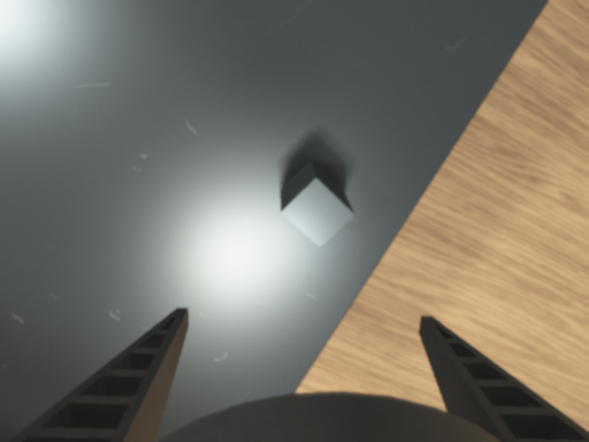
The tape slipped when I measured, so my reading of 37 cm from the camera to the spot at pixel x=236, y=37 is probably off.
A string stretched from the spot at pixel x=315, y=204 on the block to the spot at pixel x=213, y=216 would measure 10.7 cm.
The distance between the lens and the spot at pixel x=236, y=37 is 37.4 cm.
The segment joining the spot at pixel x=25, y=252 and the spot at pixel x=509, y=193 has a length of 107.5 cm.
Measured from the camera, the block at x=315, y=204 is 36.7 cm away.
